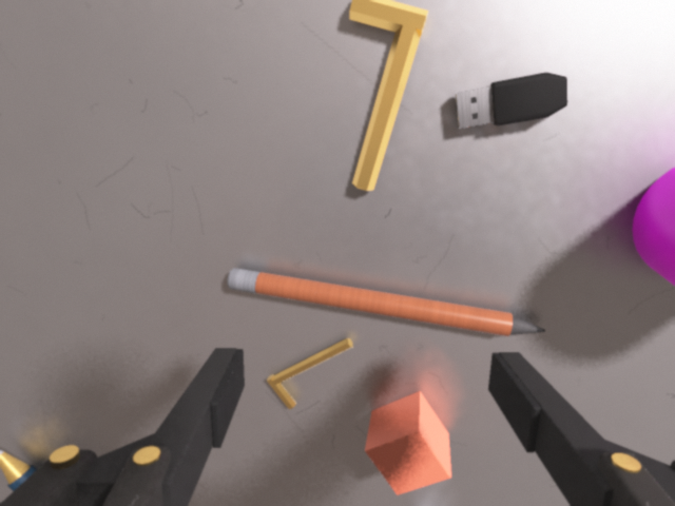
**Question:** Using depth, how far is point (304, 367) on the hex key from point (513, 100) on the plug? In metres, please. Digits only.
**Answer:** 0.14

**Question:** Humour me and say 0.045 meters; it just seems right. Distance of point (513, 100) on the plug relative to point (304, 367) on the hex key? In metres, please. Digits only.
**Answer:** 0.14

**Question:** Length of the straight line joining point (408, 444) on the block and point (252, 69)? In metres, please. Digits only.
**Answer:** 0.161

